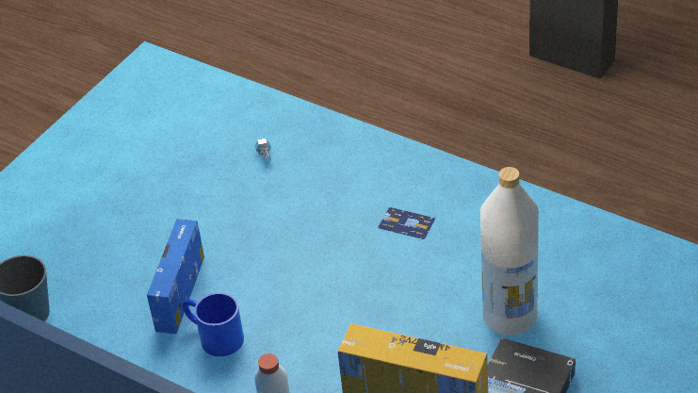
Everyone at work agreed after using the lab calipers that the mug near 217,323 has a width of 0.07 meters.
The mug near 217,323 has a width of 0.07 meters.
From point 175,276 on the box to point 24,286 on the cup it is 0.27 meters.
